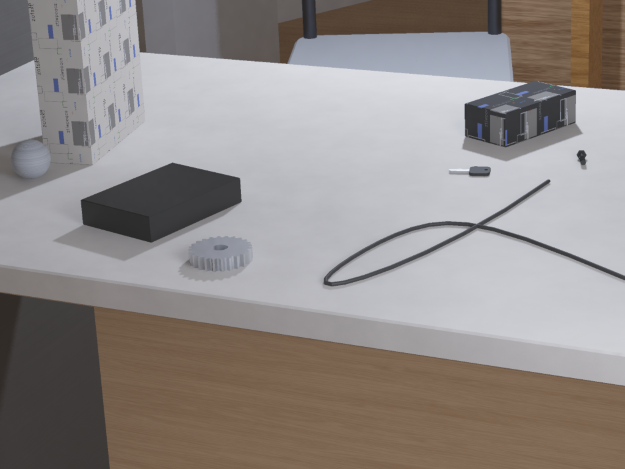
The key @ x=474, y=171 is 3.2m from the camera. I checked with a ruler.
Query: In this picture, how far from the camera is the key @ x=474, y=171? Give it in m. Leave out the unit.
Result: 3.2
